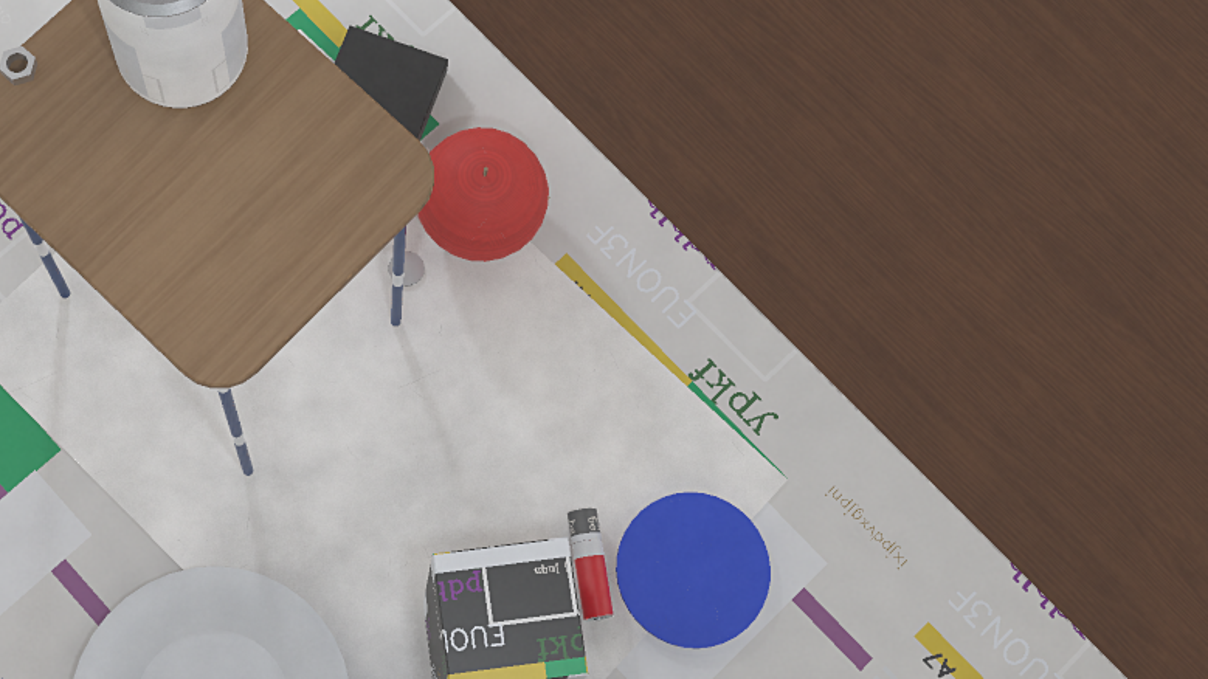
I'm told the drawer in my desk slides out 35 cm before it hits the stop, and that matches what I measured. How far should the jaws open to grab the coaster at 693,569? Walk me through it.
Depth ≈ 124.8 cm
Edges: (616, 569), (769, 569)
Apparent size = 769 - 616 = 153 px
Focal length ≈ 2050 px
Actual size = depth * apparent size / focal length = 124.8 * 153 / 2050 = 9.3 cm
